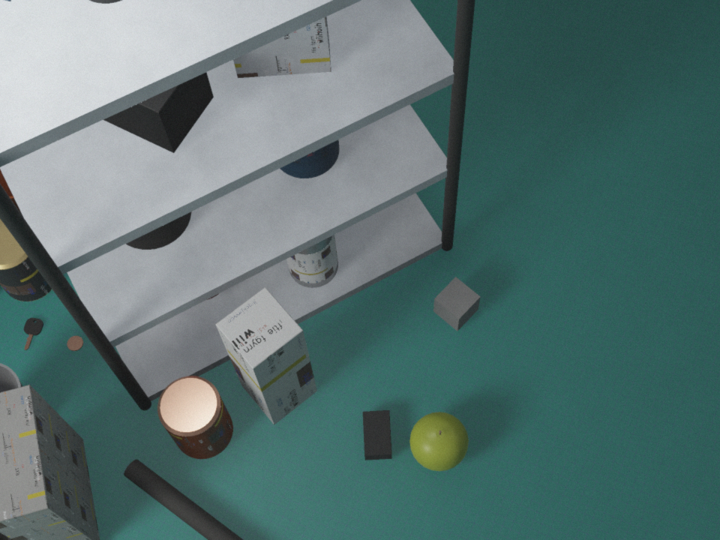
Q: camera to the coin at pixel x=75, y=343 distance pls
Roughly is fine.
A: 142 cm
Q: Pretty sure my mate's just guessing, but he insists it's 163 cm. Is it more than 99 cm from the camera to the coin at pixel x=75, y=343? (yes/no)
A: yes
